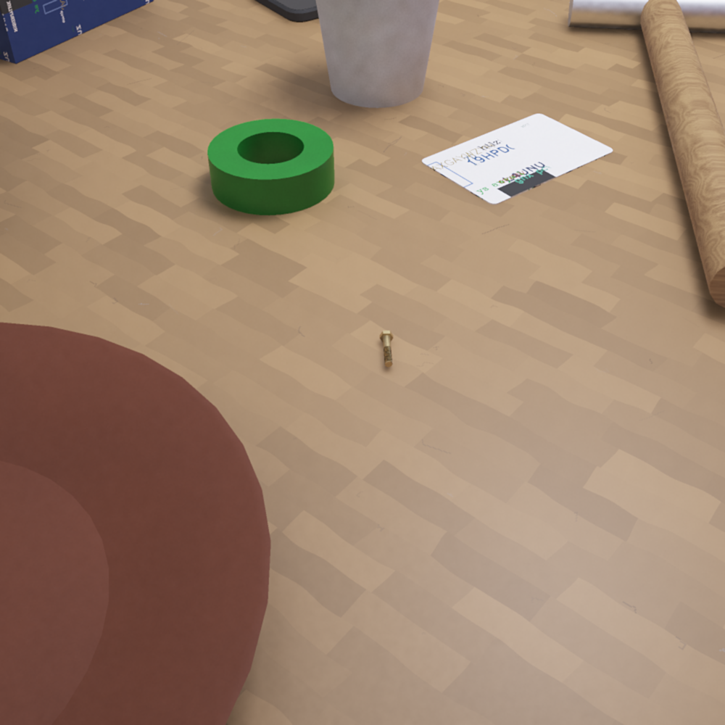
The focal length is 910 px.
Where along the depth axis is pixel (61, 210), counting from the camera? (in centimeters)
In camera coordinates, pixel (61, 210) has a depth of 43.1 cm.
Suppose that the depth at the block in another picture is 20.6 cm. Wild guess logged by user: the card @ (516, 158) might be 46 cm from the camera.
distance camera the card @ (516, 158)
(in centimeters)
The distance between the lens and the card @ (516, 158) is 46.4 cm.
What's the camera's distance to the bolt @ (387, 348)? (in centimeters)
Measured from the camera, the bolt @ (387, 348) is 34.8 cm away.
